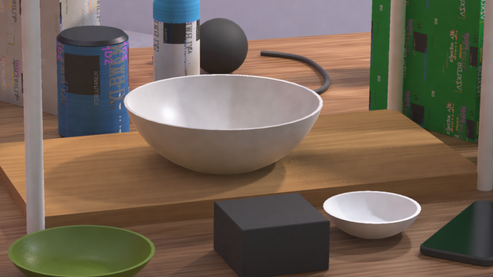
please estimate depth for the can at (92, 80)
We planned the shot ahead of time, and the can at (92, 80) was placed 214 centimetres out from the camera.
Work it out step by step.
Distance: about 214.0 cm (given)
There's nothing to calculate: the depth is 214.0 cm.
